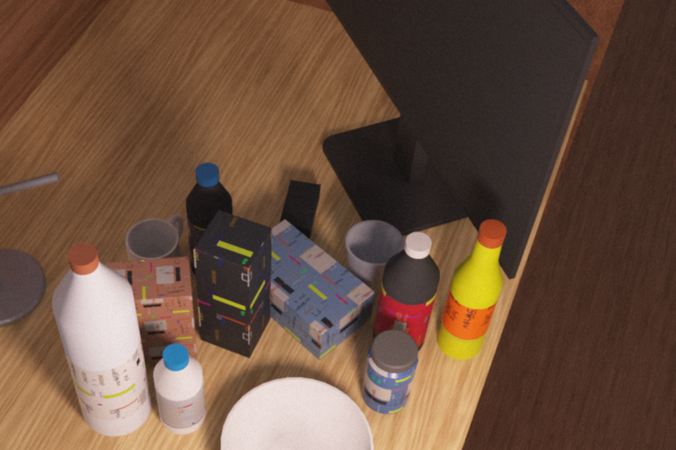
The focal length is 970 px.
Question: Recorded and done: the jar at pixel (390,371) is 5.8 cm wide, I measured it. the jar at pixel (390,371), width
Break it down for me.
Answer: Actual size = 5.8 cm (as stated)
No estimate is needed, so the answer is 5.8 cm.
